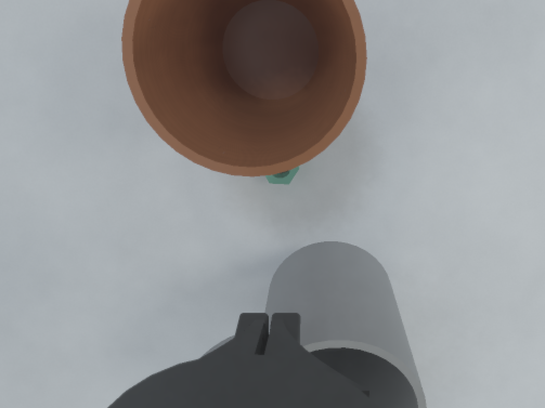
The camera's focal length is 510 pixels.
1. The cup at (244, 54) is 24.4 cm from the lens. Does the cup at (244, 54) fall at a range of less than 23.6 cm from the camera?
No.
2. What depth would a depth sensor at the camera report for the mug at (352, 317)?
20 cm.
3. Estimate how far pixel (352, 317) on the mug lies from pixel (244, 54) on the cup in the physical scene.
I get 13.2 cm.
